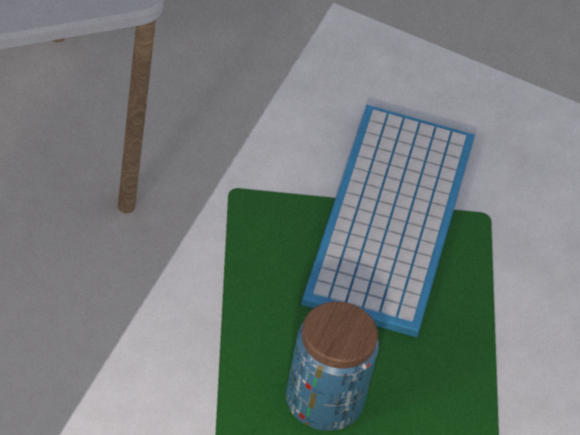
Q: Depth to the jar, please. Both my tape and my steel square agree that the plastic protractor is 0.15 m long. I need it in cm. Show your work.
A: Real size ≈ 14.0 cm
Edges: (316, 428), (348, 303)
Size in pixels = √((348 - 316)² + (428 - 303)²) = 129 px
Focal length ≈ 2380 px
Distance from the camera = focal length · real size / size in pixels = 2380 · 14.0 / 129 = 258.3 cm
